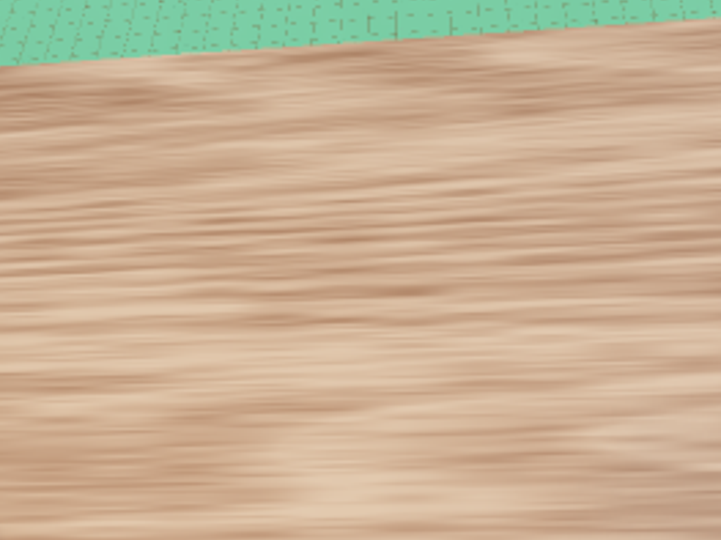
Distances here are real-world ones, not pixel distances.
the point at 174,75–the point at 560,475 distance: 19.9cm
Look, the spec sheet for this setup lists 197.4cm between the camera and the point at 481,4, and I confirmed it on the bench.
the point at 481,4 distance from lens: 197.4cm
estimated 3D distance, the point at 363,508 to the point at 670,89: 17.3cm
